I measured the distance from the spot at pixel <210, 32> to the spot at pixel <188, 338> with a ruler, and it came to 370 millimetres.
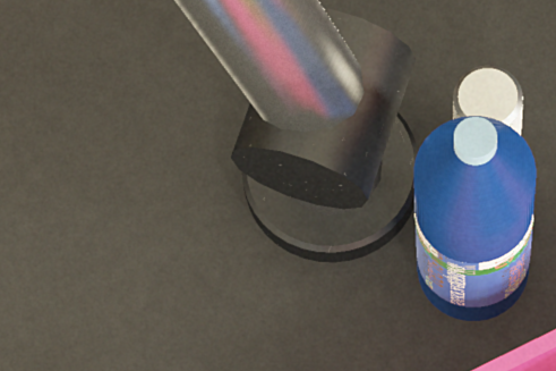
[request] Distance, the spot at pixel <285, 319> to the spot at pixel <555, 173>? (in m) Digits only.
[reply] 0.23
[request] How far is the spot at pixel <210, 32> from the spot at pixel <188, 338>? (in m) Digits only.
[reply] 0.37
